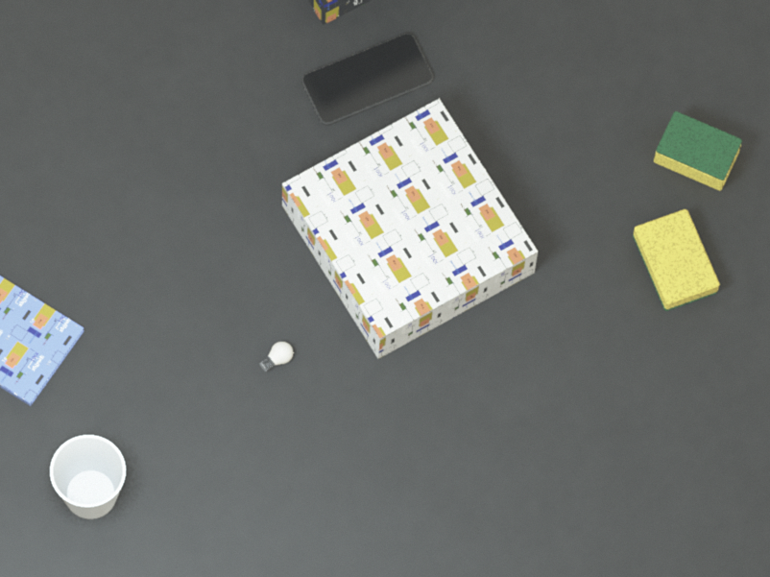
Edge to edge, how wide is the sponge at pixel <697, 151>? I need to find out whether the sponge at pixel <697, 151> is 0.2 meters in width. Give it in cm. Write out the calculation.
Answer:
Distance: about 542.5 cm
Endpoints: (662, 135), (732, 165)
Apparent size = sqrt((732 - 662)^2 + (165 - 135)^2) = 76 px
Focal length: about 4330 px
Physical size = distance * apparent size / focal length = 542.5 * 76 / 4330 = 9.5 cm
